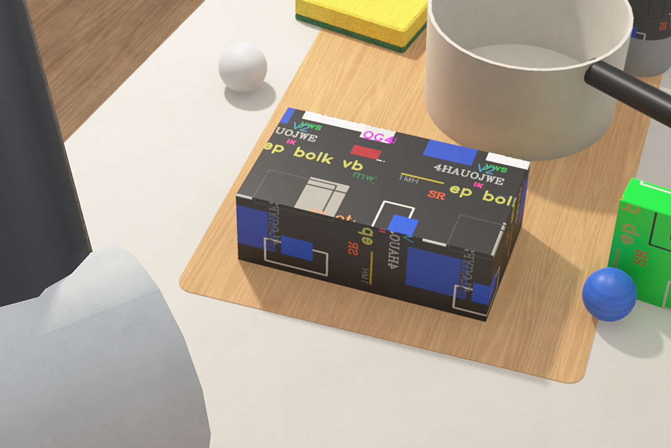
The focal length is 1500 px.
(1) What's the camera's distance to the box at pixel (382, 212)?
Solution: Its depth is about 43.2 in.
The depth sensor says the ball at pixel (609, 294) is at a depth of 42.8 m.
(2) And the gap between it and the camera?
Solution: 42.8 m can't be right. It looks like about 42.8 in.
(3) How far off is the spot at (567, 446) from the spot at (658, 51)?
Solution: roughly 17.4 in
